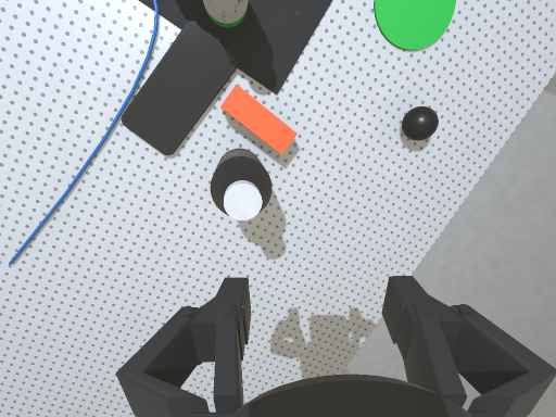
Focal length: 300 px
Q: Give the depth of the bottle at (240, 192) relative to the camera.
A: Close to 23 centimeters.
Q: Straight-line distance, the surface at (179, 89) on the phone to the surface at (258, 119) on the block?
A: Approximately 9.9 centimeters.
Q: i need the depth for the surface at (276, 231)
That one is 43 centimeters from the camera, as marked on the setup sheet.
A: The camera is 43 centimeters from the surface at (276, 231).
